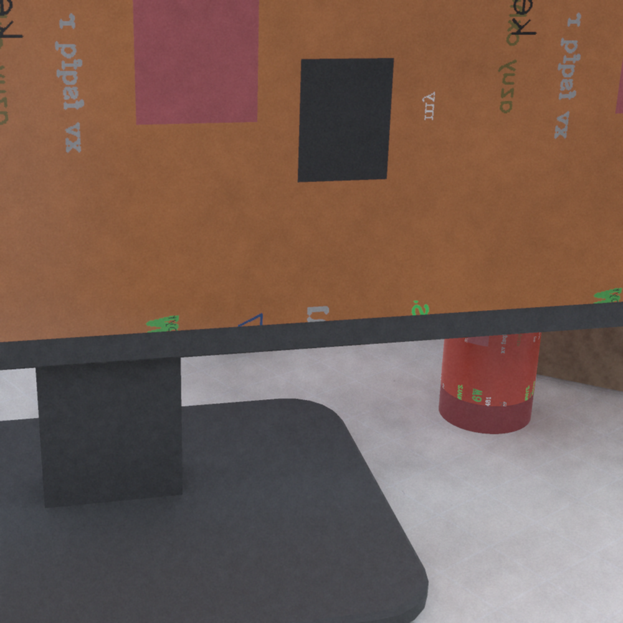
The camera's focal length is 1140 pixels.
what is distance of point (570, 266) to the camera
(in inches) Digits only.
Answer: 17.9
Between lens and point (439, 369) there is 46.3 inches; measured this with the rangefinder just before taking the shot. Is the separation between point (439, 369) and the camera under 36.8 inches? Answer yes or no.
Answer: No.
